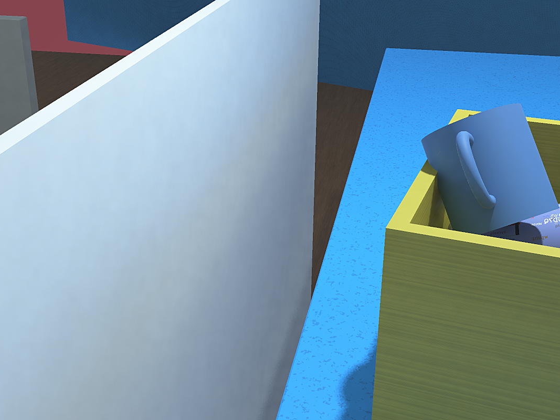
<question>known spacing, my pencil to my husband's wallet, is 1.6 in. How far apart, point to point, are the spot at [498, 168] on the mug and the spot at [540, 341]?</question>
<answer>5.6 in</answer>
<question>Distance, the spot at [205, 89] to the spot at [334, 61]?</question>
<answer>153.6 in</answer>
